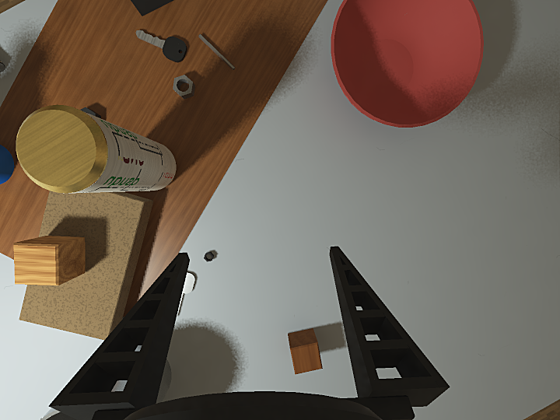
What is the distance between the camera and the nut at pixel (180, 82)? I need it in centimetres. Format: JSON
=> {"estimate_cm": 27.6}
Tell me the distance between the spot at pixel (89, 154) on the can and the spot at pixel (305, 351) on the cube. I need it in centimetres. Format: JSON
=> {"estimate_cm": 26.9}
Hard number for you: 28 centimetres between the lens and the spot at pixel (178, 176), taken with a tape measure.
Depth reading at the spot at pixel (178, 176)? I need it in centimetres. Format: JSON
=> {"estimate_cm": 28}
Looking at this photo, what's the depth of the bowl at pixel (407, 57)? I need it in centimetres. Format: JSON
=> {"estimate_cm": 28}
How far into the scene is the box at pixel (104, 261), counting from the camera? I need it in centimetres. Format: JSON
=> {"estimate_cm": 26}
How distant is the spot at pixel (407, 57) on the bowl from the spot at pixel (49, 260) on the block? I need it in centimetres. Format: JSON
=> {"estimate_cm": 39.9}
